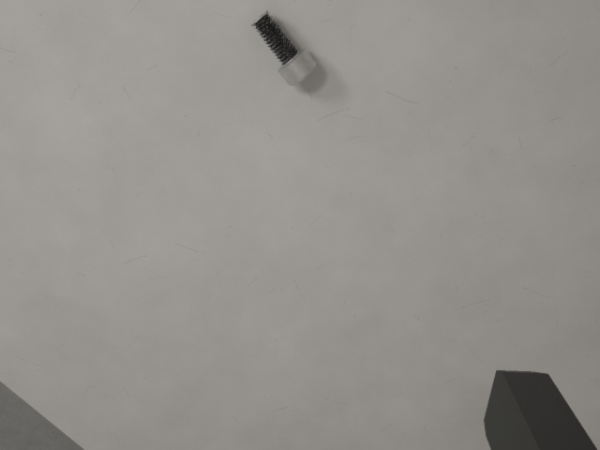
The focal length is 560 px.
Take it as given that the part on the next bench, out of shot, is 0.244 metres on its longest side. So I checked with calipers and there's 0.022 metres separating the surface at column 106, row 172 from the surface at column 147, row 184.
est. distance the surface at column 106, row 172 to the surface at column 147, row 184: 0.022 metres
